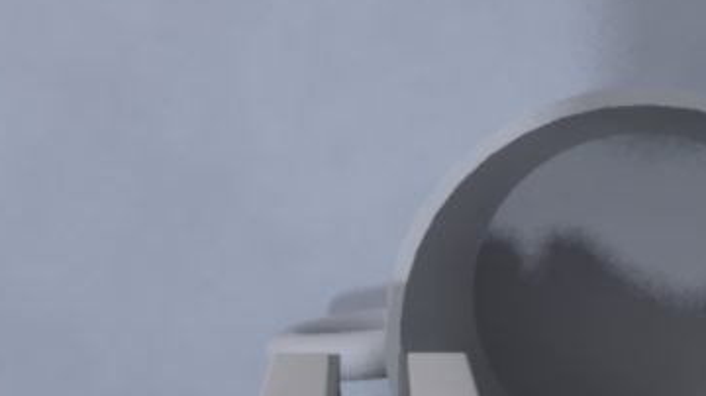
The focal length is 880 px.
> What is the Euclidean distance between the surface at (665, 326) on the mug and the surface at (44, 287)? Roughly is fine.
about 0.18 metres
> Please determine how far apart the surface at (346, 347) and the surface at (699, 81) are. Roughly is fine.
about 0.11 metres
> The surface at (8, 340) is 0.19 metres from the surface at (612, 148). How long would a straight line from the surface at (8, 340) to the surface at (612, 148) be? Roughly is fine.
0.19 metres
